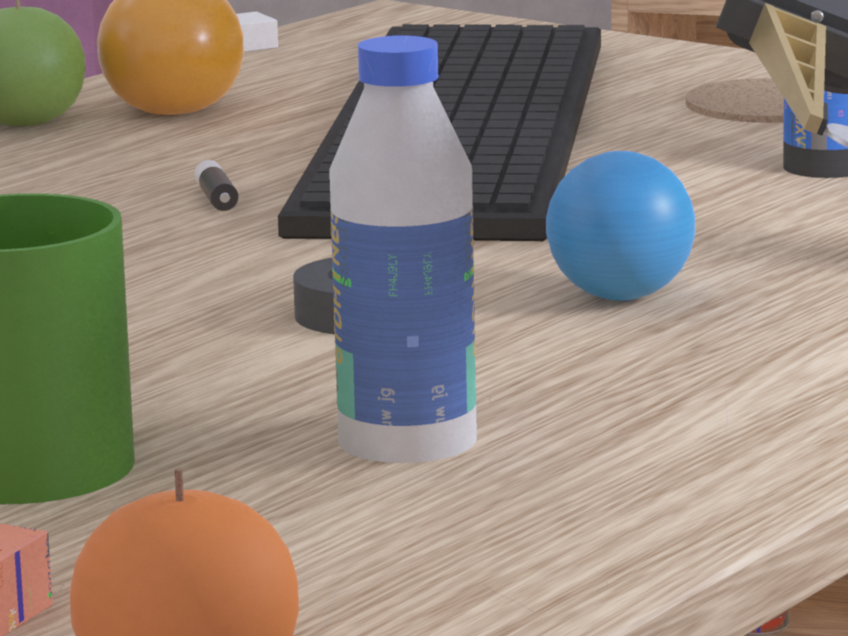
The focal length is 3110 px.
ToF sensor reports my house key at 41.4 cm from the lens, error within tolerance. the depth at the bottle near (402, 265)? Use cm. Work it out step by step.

Physical size ≈ 5.4 cm
Endpoints: (331, 251), (472, 247)
Size in pixels = √((472 − 331)² + (251 − 247)²) = 141 px
Depth = focal length × physical size / size in pixels = 3110 × 5.4 / 141 = 119.1 cm
